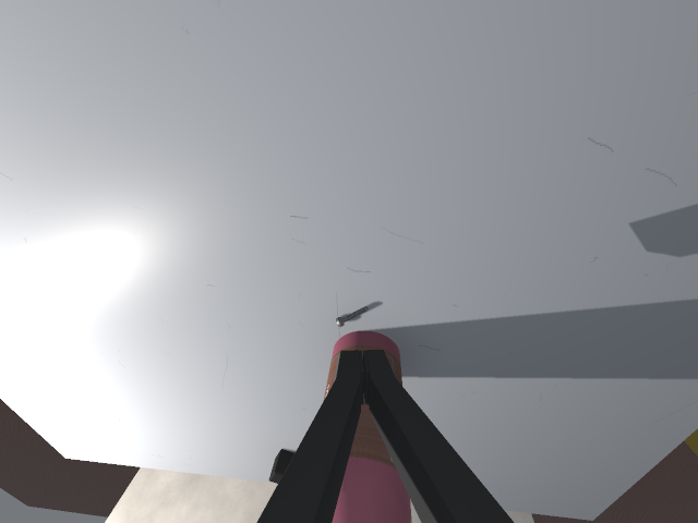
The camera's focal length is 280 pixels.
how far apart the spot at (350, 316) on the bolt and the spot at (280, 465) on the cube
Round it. About 9 in apart.
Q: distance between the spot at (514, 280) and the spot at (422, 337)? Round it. That's roughly 3 in.
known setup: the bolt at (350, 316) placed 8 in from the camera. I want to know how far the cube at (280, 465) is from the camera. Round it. Depth: 12 in.
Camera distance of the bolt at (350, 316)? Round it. 8 in from the camera.
